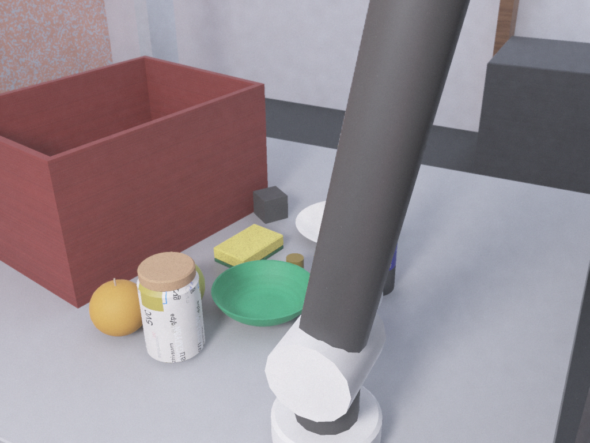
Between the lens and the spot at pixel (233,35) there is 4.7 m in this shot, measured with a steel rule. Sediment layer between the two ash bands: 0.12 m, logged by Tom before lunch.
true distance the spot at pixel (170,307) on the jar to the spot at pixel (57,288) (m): 0.328
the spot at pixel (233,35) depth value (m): 4.7
